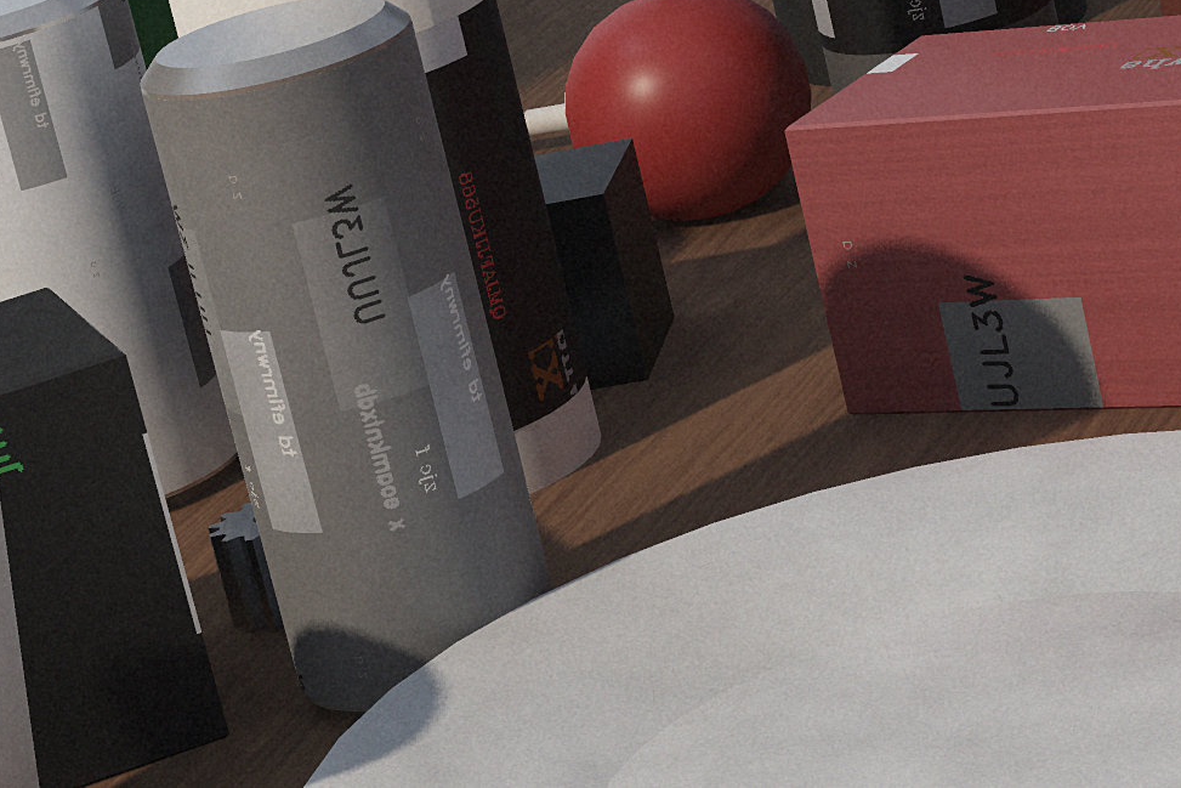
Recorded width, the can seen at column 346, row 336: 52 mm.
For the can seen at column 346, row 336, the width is 52 mm.
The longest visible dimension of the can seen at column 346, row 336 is 128 mm.
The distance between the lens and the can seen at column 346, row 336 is 815 mm.
